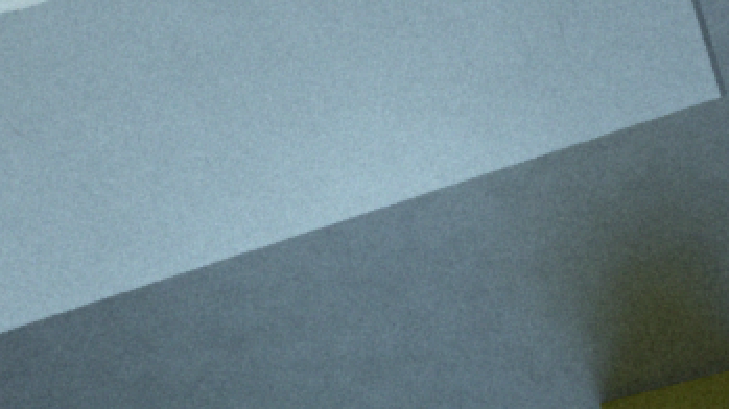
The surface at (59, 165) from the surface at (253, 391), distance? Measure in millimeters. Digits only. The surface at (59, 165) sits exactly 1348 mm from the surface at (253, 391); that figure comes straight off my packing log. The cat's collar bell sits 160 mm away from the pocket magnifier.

1348

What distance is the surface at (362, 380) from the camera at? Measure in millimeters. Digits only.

1660

